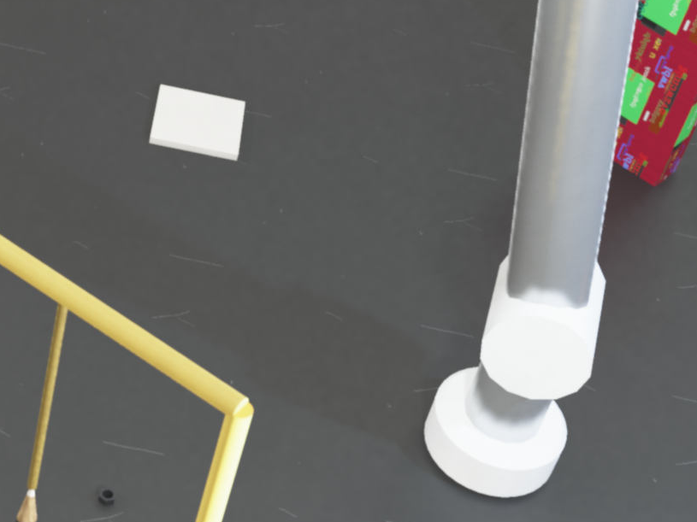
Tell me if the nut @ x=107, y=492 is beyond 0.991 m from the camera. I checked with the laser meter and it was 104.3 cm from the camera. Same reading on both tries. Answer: Yep
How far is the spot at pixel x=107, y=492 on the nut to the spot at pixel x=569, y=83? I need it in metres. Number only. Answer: 0.373
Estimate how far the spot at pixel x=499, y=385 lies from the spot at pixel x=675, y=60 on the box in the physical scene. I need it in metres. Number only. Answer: 0.384
